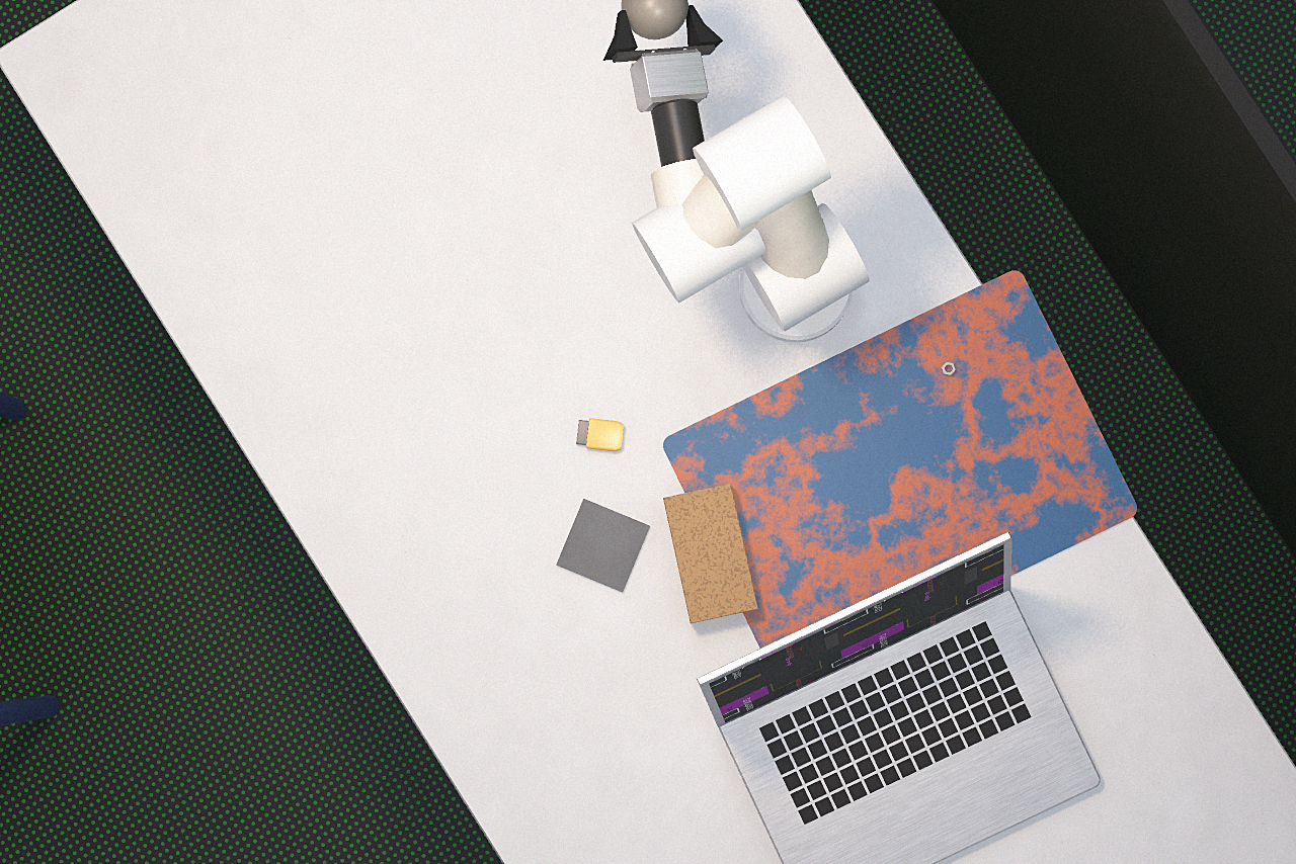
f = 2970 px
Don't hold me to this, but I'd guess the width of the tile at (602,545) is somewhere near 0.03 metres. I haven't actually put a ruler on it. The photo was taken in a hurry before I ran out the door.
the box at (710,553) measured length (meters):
0.13
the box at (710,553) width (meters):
0.07
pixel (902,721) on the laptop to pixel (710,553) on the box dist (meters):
0.27
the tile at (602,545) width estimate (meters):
0.07
